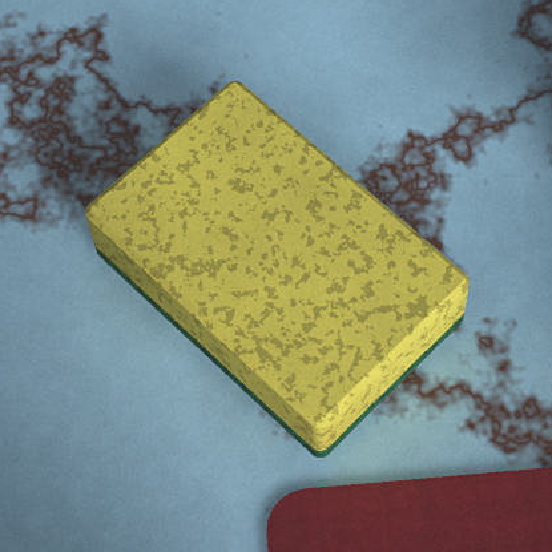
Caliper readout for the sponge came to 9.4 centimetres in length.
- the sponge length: 9.4 centimetres.
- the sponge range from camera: 45.7 centimetres.
